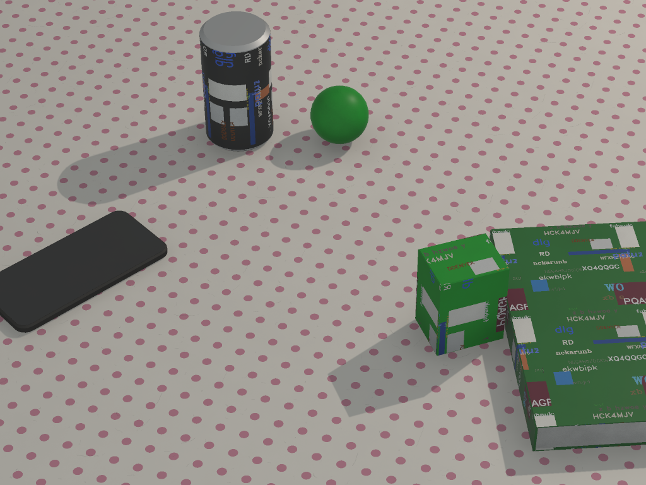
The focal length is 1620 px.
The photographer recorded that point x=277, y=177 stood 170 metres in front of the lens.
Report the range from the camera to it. It looks closer to 1.53 metres, so I'd double-check that 170 metres.
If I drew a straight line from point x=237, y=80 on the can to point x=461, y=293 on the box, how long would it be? Approx. 0.33 metres.
